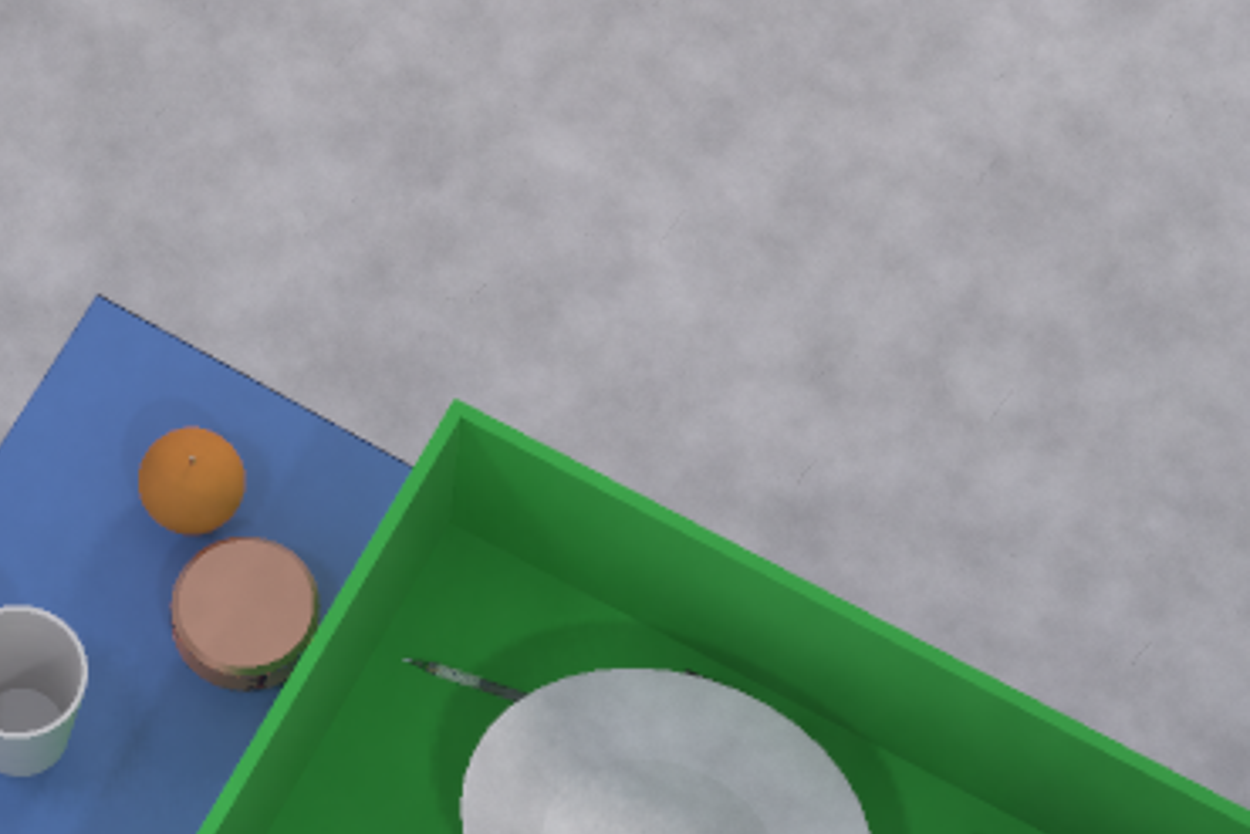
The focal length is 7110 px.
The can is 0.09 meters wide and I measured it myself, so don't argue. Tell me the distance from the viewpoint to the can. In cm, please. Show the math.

True size = 9.0 cm, as given
Edge pixels: (173, 614), (319, 614)
Size in pixels = 319 - 173 = 146 px
Distance = focal length * true size / size in pixels = 7110 * 9.0 / 146 = 438.3 cm
